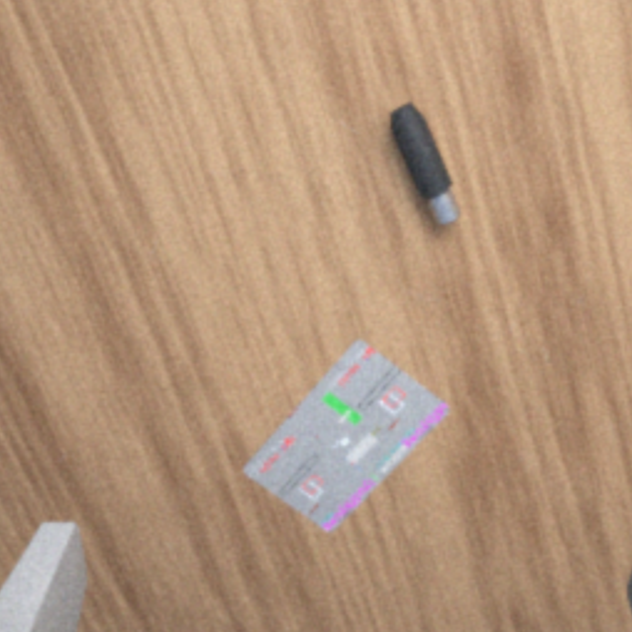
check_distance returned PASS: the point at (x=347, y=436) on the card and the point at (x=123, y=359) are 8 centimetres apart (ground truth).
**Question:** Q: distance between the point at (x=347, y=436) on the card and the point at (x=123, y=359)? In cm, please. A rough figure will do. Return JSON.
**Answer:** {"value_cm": 8}

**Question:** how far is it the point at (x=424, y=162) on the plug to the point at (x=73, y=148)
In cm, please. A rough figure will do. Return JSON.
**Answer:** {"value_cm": 11}

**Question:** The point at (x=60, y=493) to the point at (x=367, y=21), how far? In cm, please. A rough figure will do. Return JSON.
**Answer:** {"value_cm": 19}

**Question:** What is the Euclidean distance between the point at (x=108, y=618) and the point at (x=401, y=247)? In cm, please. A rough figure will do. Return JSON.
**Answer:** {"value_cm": 18}

